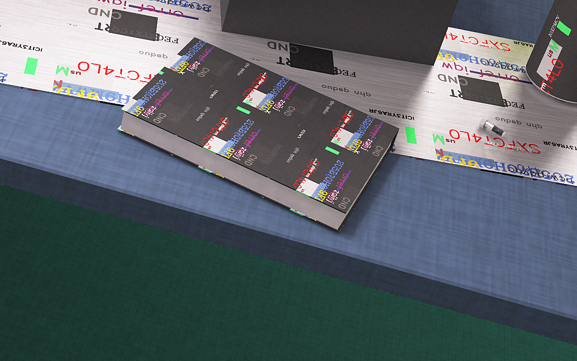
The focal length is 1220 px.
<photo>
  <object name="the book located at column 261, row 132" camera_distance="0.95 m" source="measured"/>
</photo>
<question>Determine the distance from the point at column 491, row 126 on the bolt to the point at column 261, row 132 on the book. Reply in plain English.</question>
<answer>Straight line: 0.226 m.</answer>
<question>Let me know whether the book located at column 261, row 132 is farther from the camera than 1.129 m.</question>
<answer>no</answer>
